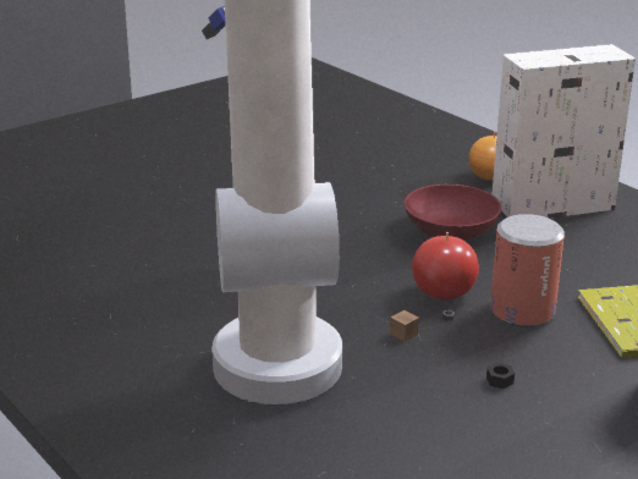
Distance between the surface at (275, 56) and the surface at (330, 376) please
33.6 centimetres

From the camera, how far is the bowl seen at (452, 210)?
151.3 centimetres

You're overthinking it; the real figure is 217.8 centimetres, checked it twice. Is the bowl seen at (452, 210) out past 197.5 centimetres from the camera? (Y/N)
Y

